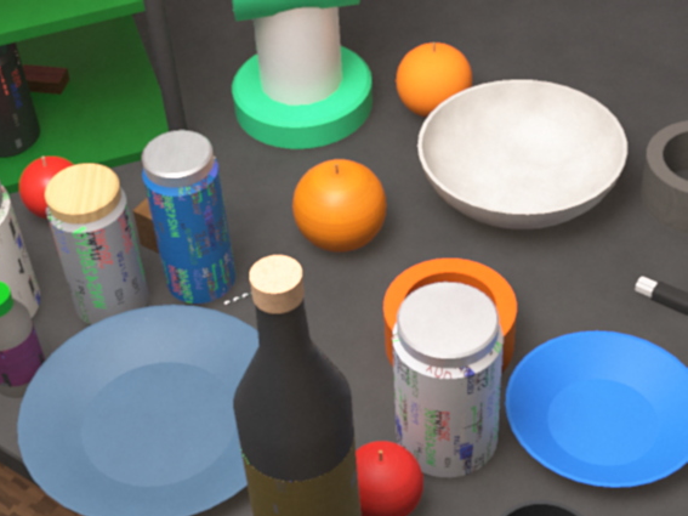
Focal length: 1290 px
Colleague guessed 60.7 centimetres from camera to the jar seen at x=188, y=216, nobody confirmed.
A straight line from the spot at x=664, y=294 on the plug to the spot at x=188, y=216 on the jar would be 40.5 centimetres long.
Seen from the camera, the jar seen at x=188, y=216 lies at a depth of 105.7 centimetres.
